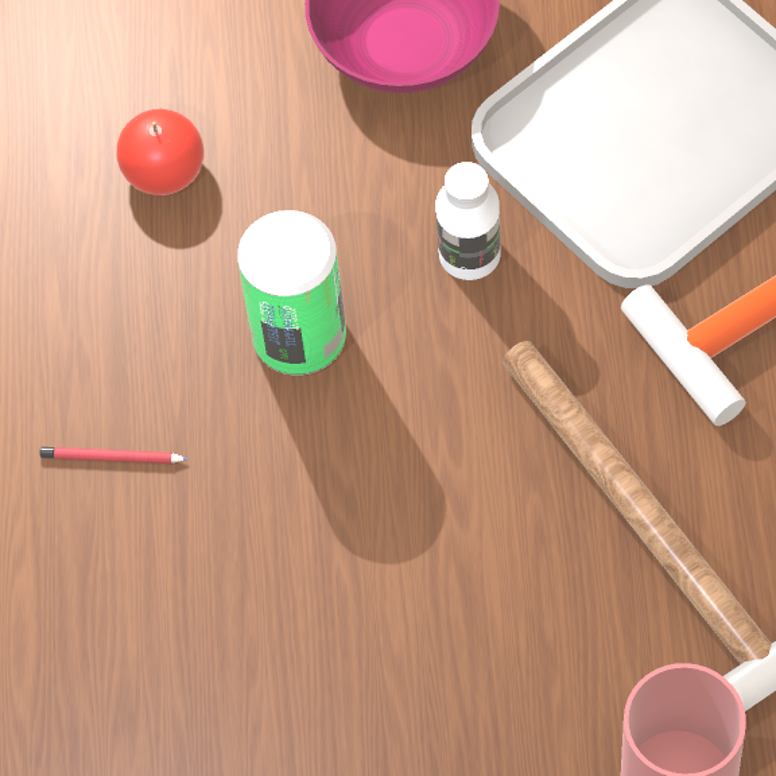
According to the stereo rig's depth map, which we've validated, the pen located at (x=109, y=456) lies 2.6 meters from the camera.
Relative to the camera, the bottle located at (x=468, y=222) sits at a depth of 2.6 meters.
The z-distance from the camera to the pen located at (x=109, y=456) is 2.6 meters.
